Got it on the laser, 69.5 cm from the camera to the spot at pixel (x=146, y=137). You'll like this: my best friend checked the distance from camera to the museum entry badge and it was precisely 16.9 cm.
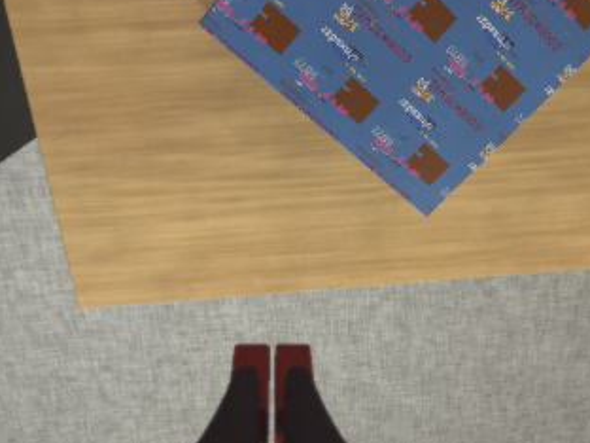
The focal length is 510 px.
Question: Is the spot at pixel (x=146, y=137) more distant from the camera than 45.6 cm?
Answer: yes

